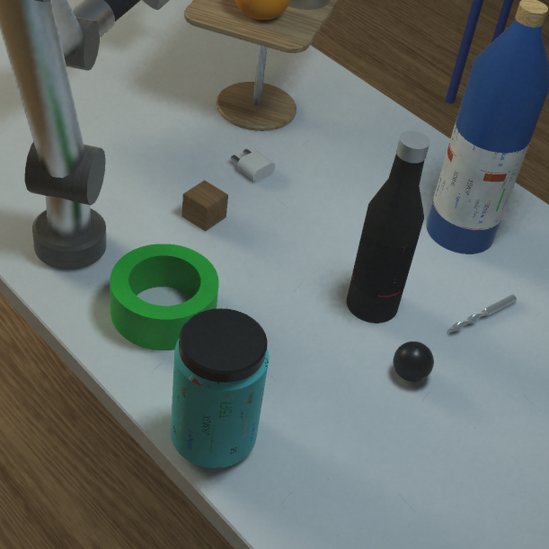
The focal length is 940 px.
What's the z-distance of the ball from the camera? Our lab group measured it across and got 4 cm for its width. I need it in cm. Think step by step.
Physical span = 4.0 cm (as stated)
Edge pixels: (394, 361), (433, 361)
Span in the image = 433 - 394 = 39 px
Depth = focal length * physical span / span in the image = 940 * 4.0 / 39 = 96.4 cm
